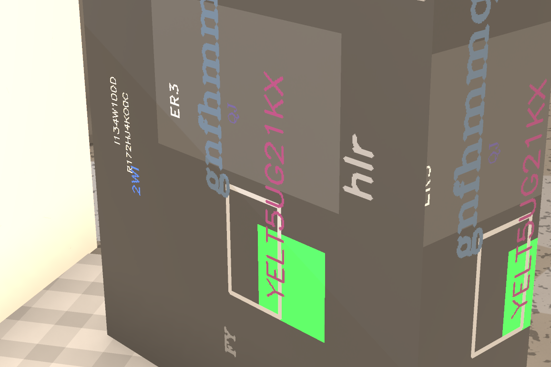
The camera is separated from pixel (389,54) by 12.2 inches.
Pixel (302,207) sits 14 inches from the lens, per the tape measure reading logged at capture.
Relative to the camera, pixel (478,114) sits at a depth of 12.6 inches.
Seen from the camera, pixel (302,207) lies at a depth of 14 inches.
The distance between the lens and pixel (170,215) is 16.3 inches.
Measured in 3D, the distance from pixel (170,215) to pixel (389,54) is 5.4 inches.
